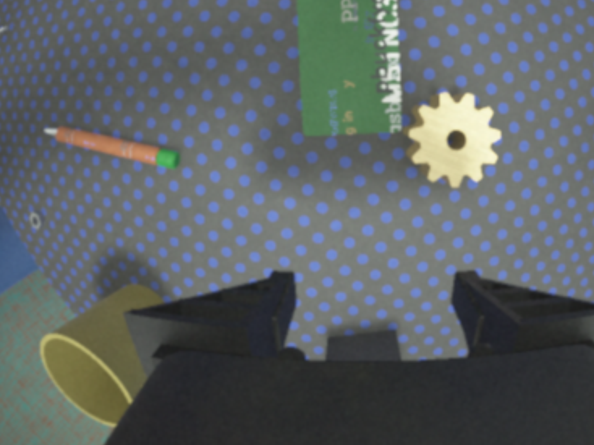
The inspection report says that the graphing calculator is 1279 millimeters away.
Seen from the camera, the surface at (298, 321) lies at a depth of 227 millimeters.
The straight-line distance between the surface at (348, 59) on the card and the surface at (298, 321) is 166 millimeters.
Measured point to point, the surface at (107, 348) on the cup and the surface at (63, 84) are 180 millimeters apart.
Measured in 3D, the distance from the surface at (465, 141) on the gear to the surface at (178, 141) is 163 millimeters.
